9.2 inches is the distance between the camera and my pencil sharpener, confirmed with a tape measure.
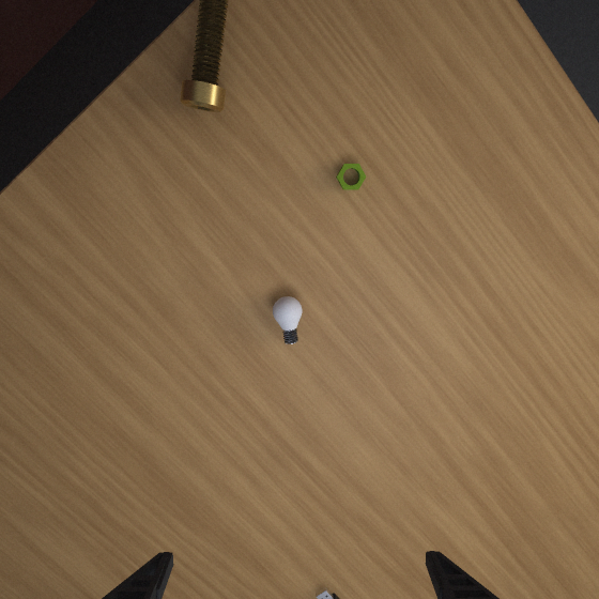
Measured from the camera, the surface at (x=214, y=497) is 17.2 inches away.
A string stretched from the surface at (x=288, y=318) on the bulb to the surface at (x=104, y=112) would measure 8.2 inches.
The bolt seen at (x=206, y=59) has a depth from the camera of 13.1 inches.
